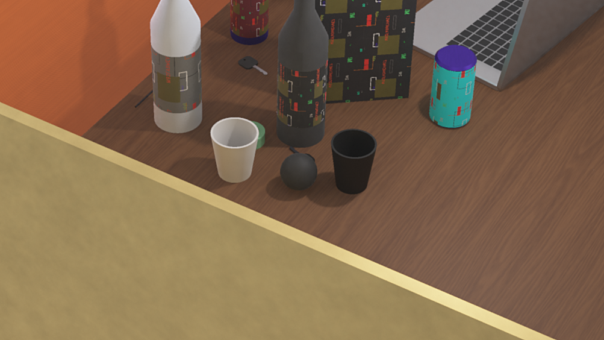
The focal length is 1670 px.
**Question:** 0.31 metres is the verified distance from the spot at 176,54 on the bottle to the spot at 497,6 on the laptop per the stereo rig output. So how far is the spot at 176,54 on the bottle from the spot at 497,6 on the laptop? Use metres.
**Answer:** 0.31 metres

